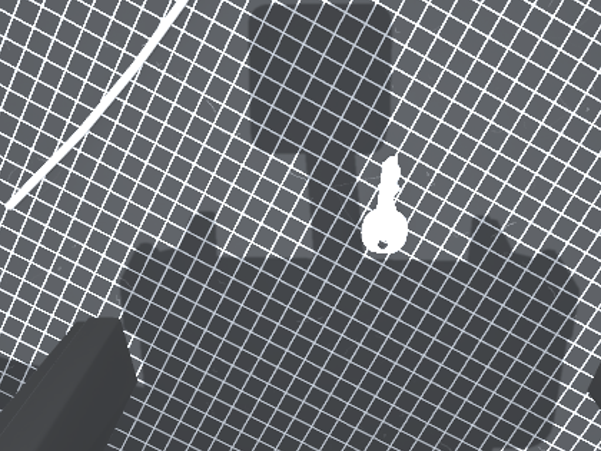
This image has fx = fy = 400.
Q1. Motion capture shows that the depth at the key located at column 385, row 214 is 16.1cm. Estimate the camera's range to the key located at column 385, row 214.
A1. The camera is 16.1cm from the key located at column 385, row 214.

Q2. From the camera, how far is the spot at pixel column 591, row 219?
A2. That's 16.1cm.

